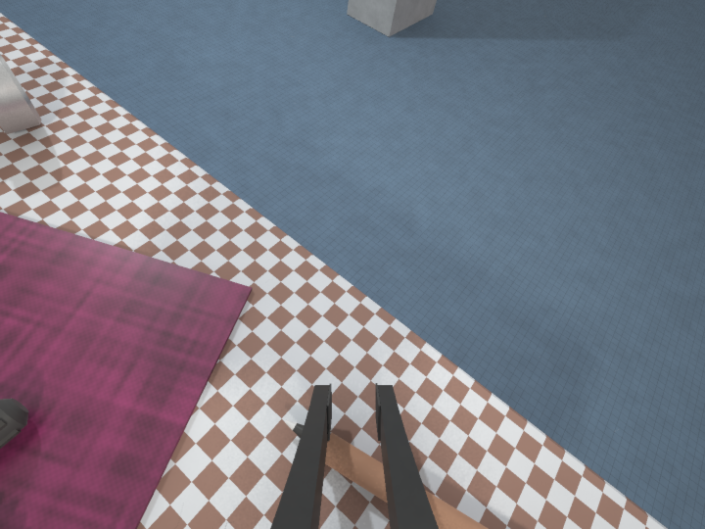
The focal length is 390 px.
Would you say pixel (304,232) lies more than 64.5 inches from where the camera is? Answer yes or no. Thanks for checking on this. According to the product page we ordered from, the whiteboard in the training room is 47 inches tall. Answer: no
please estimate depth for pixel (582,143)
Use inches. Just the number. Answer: 63.7
